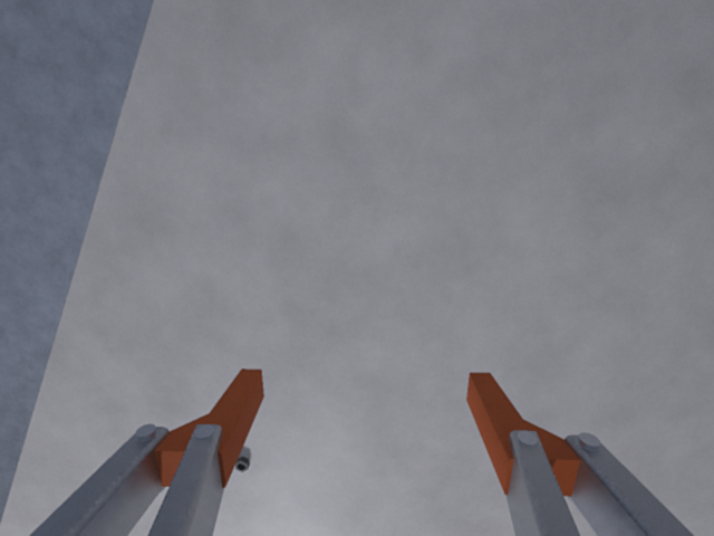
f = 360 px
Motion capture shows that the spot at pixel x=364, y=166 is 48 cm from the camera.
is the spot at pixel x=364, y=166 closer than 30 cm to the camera no
